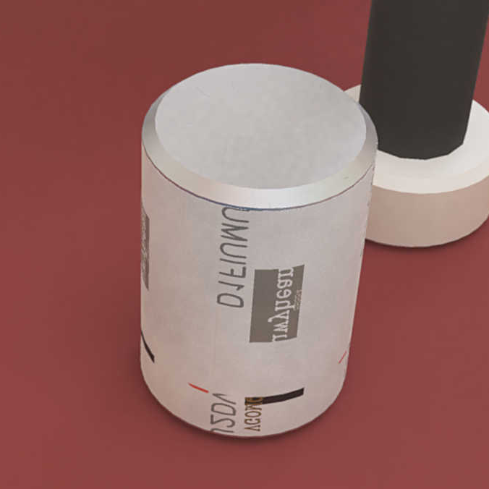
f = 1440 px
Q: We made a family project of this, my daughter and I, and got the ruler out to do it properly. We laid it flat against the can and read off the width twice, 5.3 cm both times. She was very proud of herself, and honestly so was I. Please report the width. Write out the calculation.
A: Physical size ≈ 5.3 cm (given)
Answer: 5.3 cm
